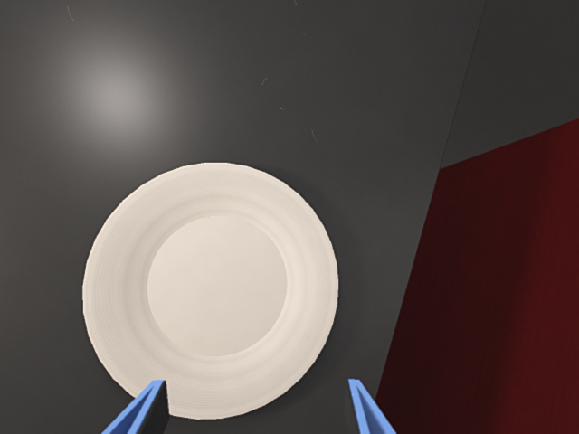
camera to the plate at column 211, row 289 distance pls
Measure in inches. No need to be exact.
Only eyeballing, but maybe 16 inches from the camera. 14
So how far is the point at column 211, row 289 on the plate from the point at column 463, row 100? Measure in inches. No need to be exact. 56
